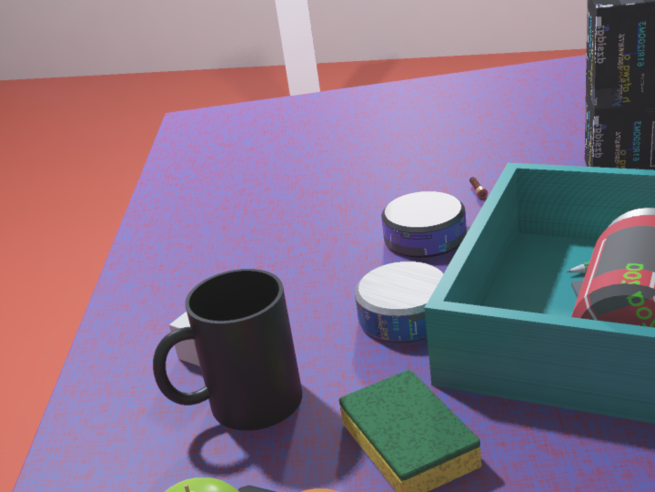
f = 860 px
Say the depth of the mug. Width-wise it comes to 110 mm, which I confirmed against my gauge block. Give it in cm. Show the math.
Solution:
True size = 11.0 cm (given)
Edges: (153, 366), (292, 341)
Size in pixels = sqrt((292 - 153)**2 + (366 - 341)**2) = 141 px
Depth = focal length * true size / size in pixels = 860 * 11.0 / 141 = 67.1 cm
